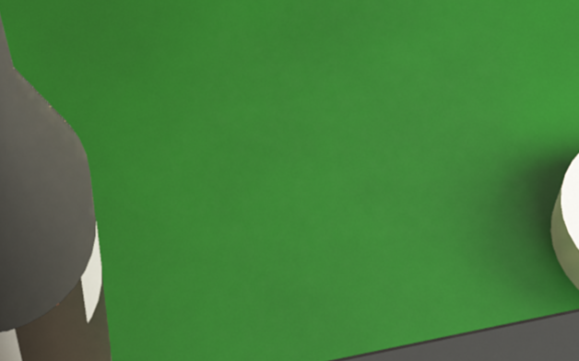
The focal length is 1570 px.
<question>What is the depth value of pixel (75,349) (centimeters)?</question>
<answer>Roughly 42 cm from the viewpoint.</answer>
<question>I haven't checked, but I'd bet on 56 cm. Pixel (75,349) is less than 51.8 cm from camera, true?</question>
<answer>Yes</answer>
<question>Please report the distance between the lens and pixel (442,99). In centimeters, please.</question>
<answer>It's about 57.3 cm away.</answer>
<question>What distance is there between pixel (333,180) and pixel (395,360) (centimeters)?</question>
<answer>It's about 35.1 cm.</answer>
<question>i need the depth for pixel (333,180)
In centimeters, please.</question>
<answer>Roughly 55.3 cm.</answer>
